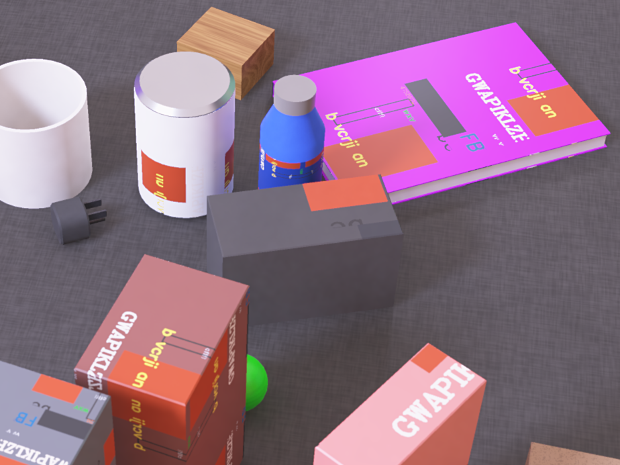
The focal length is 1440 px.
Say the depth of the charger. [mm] The distance from the camera to the charger is 1075 mm.
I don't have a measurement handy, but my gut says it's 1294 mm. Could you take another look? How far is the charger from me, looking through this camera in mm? The charger is at a depth of 1075 mm.
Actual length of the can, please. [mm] The longest visible dimension of the can is 126 mm.
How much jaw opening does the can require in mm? Edge to edge, the can spans 72 mm.
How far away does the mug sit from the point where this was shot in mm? Relative to the camera, the mug sits at a depth of 1079 mm.
